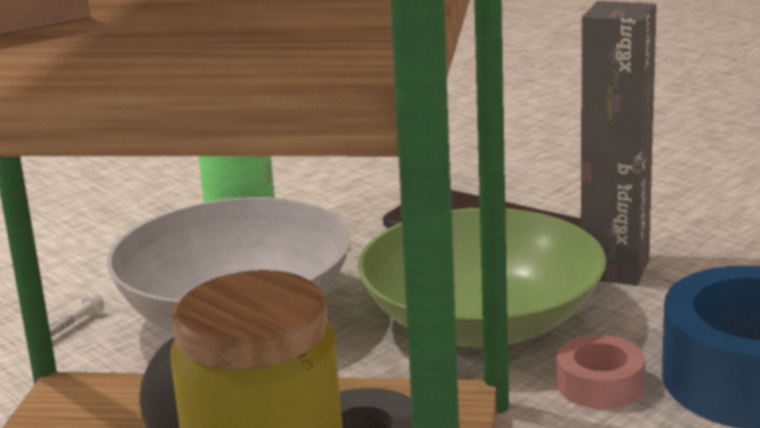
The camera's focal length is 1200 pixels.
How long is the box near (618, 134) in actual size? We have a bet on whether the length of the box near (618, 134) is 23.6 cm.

19.5 cm

